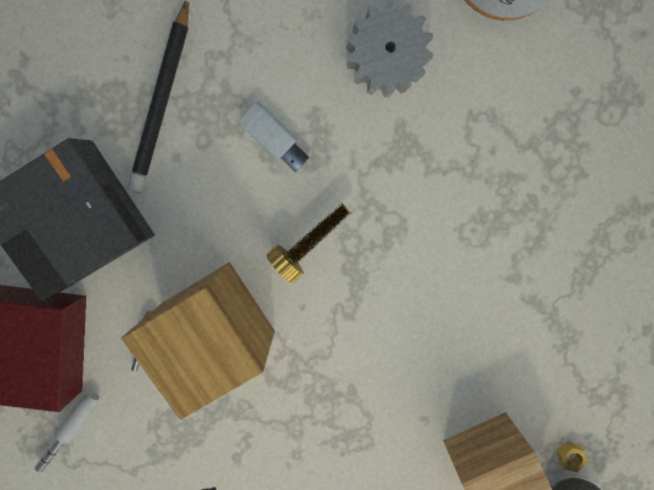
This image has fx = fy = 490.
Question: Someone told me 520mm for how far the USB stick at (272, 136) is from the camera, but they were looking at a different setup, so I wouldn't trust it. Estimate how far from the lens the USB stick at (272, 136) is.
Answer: The USB stick at (272, 136) has a depth from the camera of 290mm.

